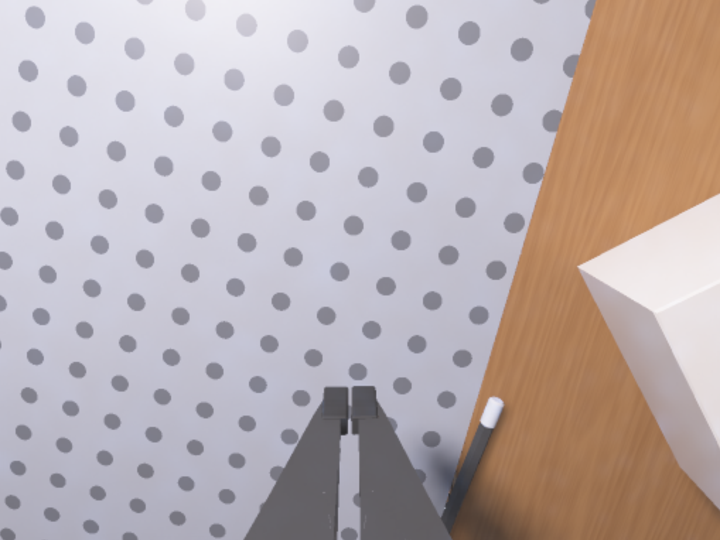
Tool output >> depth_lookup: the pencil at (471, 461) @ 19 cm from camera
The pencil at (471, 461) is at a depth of 19 cm.
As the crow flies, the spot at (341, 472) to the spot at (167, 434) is 7 cm.
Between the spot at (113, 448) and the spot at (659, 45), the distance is 26 cm.
